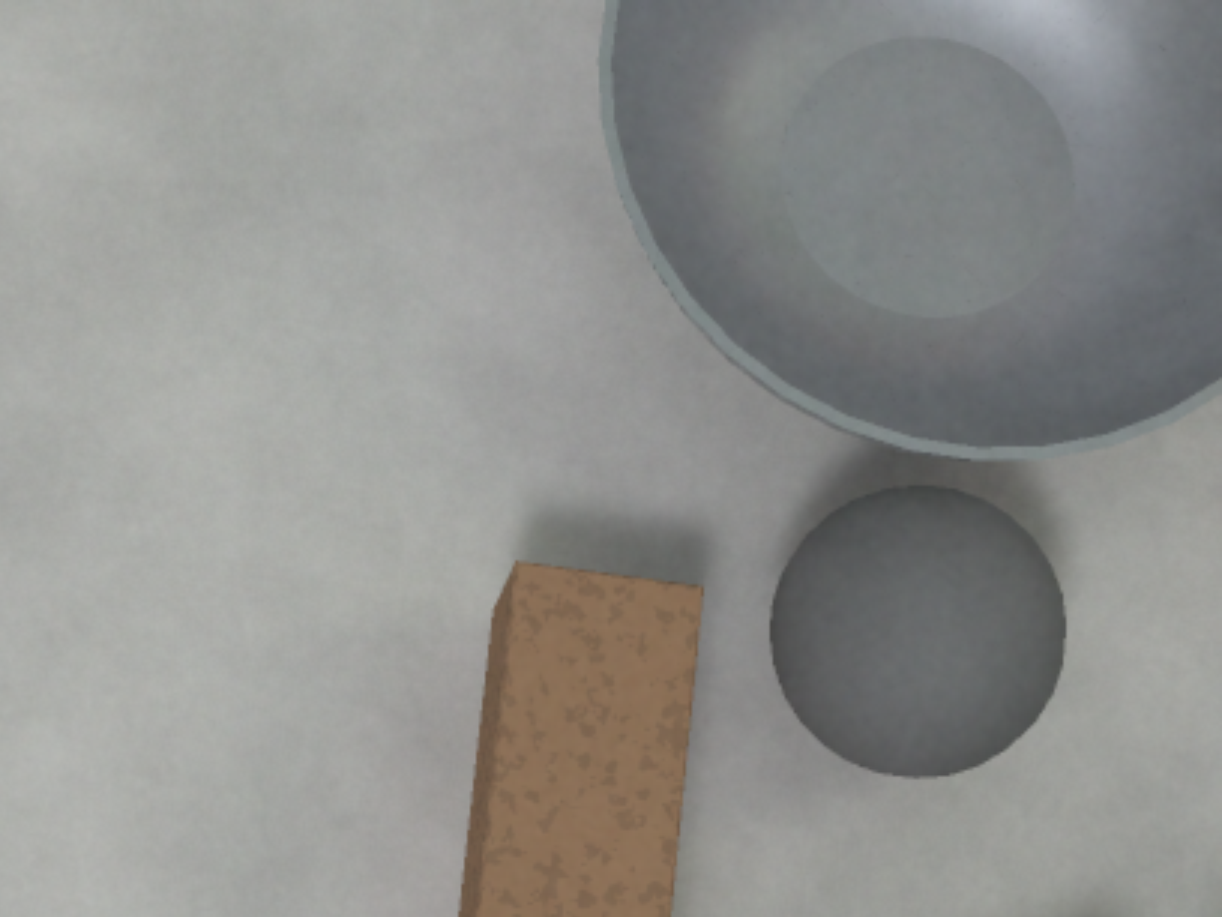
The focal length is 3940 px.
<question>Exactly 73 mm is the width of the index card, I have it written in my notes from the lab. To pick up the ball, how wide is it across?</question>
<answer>65 mm</answer>
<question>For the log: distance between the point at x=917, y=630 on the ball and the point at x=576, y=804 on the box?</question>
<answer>84 mm</answer>
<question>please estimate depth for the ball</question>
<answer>864 mm</answer>
